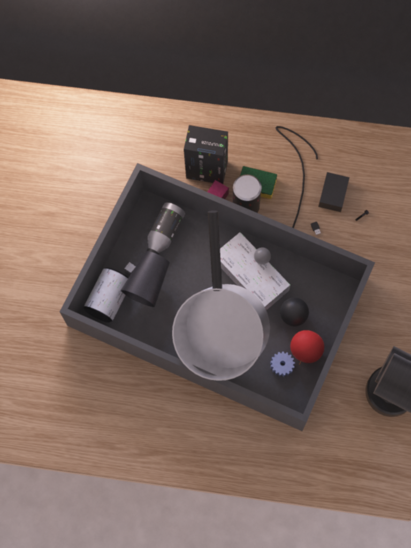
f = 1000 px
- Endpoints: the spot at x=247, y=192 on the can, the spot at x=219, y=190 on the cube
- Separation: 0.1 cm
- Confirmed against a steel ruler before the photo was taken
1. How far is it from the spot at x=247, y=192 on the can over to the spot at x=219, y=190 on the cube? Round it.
It looks closer to 0.1 m, so I'd double-check that 0.1 cm.
